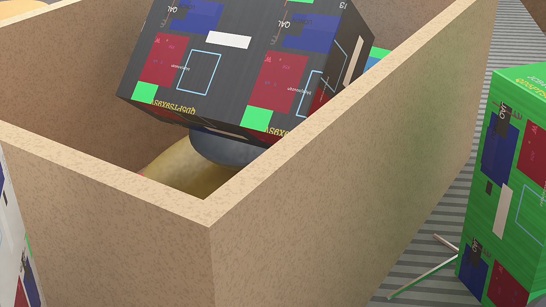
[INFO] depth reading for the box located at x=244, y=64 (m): 0.4
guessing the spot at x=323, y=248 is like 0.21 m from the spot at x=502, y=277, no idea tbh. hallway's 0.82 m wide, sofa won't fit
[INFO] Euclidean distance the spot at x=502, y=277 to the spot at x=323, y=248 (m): 0.14
